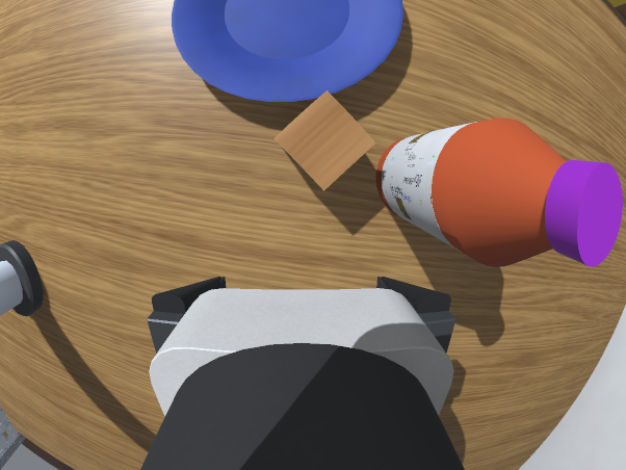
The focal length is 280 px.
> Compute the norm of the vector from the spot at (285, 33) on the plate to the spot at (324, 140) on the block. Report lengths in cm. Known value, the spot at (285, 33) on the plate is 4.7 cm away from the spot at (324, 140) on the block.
4.7
